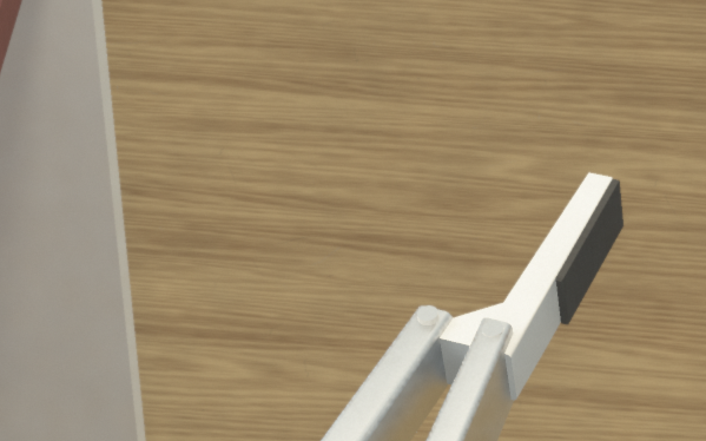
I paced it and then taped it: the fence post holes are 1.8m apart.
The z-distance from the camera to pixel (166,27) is 2.03m.
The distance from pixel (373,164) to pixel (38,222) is 0.61m.
